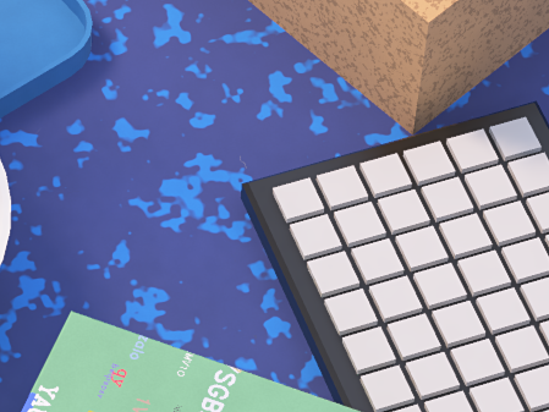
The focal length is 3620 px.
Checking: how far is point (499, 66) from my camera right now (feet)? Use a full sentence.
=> The distance from the camera to point (499, 66) is 5 ft.
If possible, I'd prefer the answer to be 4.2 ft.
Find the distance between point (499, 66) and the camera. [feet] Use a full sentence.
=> The distance between the lens and point (499, 66) is 5 ft.
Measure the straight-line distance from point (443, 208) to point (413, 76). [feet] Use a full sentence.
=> Measured point to point, point (443, 208) and point (413, 76) are 0.2 ft apart.
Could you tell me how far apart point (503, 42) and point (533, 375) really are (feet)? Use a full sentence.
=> A straight line from point (503, 42) to point (533, 375) would be 0.5 ft long.
